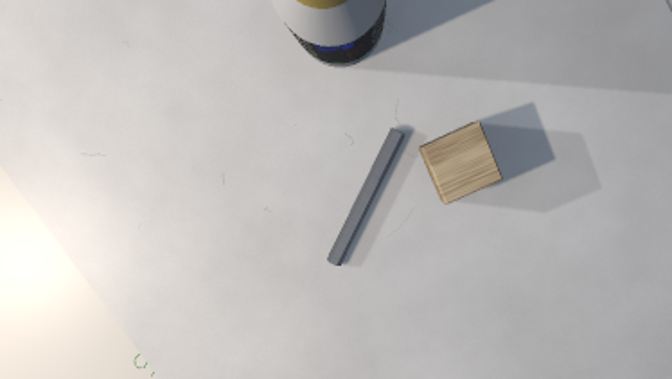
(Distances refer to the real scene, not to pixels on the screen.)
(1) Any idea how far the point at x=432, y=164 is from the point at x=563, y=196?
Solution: 76 mm
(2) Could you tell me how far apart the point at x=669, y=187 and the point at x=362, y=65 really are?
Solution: 164 mm
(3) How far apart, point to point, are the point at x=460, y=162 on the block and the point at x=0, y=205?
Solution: 236 mm
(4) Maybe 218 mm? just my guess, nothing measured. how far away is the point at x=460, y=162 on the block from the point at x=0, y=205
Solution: 236 mm
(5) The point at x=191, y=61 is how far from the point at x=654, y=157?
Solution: 233 mm
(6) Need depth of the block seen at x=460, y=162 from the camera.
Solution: 299 mm
